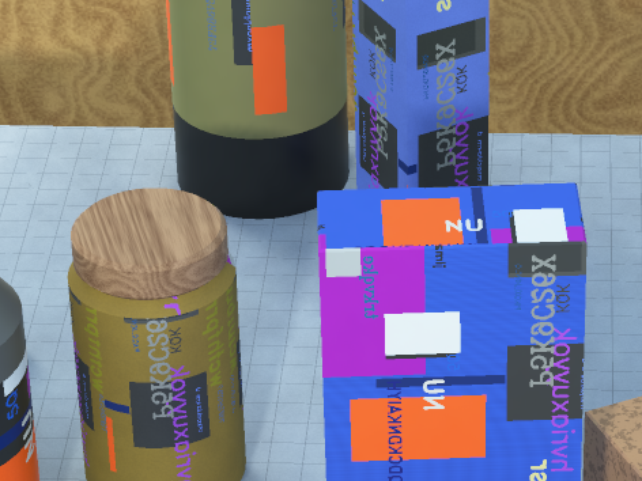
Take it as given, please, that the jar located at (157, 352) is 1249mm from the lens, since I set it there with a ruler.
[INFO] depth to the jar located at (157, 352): 1249mm.
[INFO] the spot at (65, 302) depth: 1450mm.
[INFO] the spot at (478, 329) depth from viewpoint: 1142mm.
